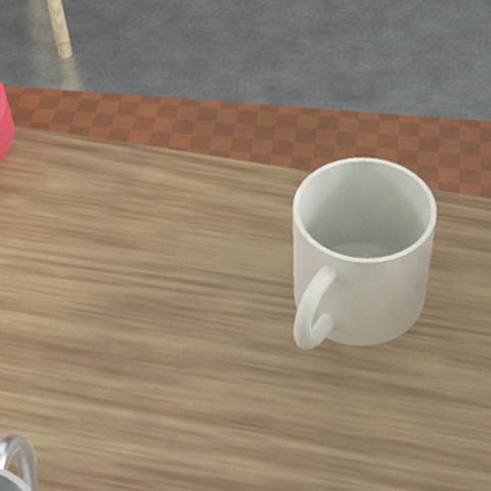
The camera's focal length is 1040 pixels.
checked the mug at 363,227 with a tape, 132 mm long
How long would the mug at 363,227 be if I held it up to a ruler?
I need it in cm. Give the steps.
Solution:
Physical size ≈ 13.2 cm (from the question)
So the length is 13.2 cm.
